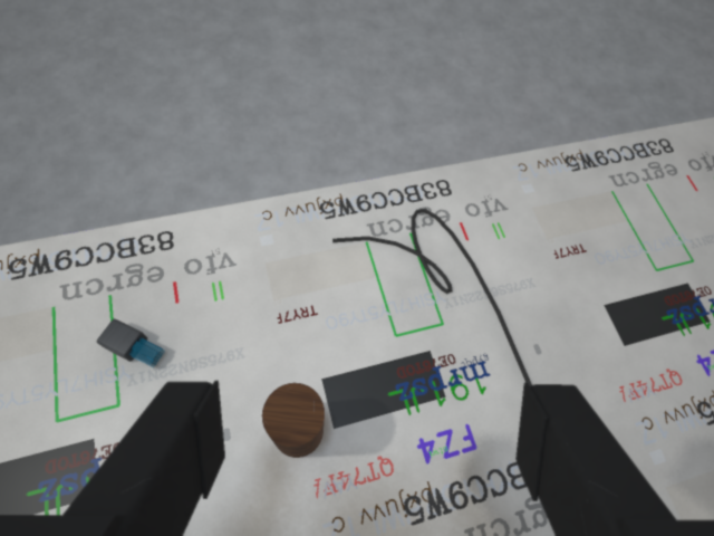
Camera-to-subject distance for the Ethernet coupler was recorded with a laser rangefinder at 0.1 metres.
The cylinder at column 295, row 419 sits 0.24 metres from the camera.
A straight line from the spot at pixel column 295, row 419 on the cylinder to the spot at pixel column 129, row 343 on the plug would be 0.12 metres long.
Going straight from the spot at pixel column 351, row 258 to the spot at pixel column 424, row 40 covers 1.35 metres.
